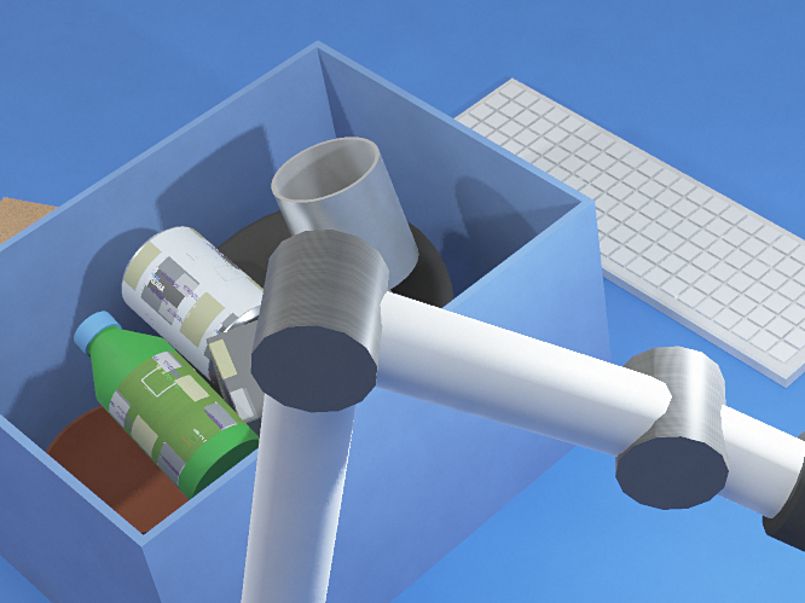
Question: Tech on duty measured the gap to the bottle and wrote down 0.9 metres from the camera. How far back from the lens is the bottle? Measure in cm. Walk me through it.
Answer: Distance = 90.0 cm (given)
Answer: 90.0 cm
